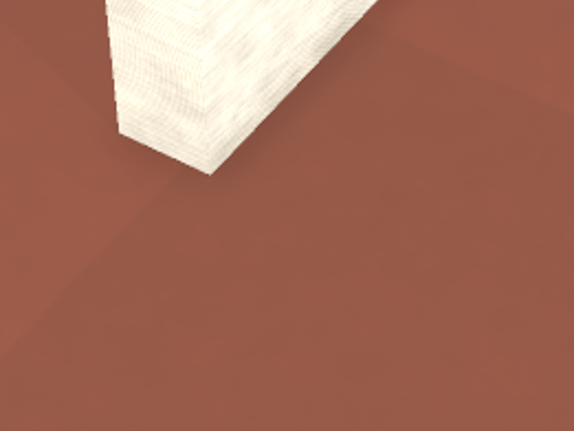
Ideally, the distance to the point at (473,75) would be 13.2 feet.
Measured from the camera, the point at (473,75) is 15.1 feet away.
